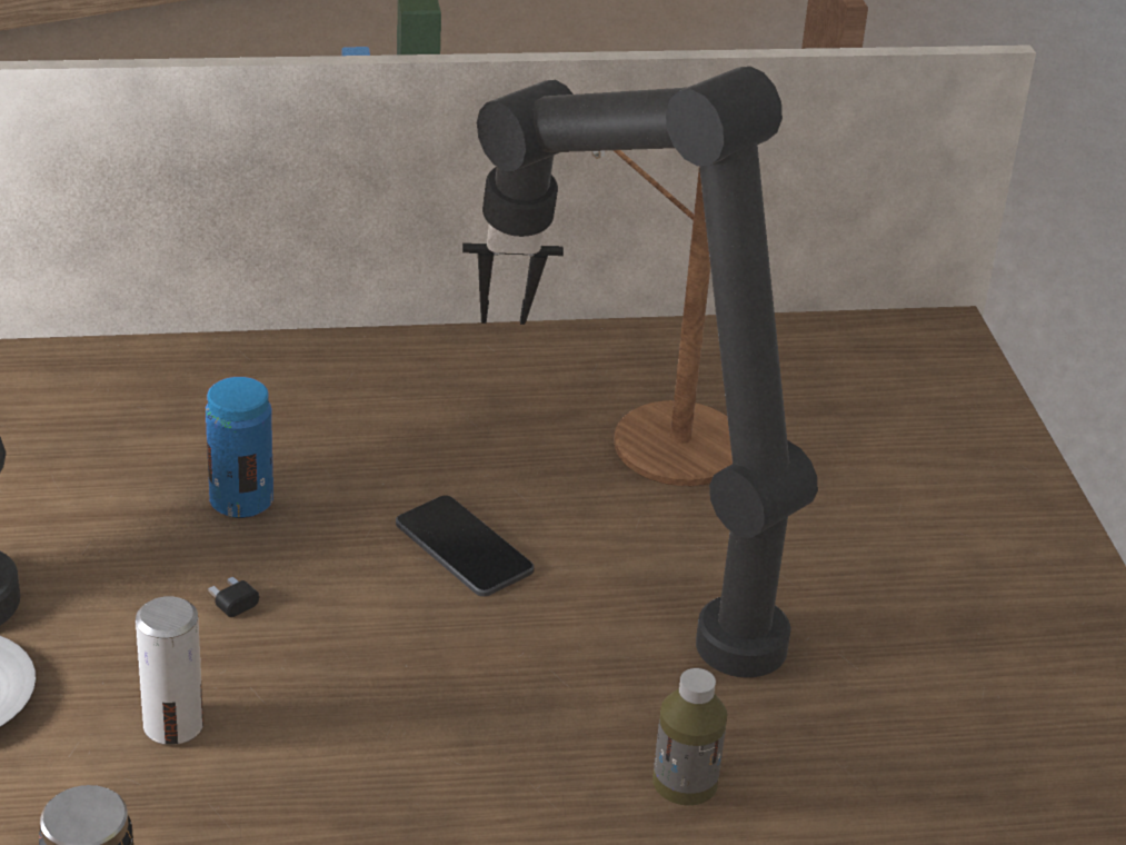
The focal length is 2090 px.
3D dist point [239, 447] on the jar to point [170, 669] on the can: 0.32 meters
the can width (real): 0.05 meters
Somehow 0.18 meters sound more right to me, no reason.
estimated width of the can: 0.05 meters
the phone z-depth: 2.09 meters
